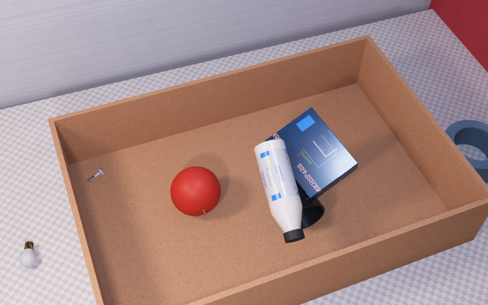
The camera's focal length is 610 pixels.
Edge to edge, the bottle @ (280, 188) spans 4.6 cm.
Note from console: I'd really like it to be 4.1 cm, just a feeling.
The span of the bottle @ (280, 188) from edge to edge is 4.6 cm.
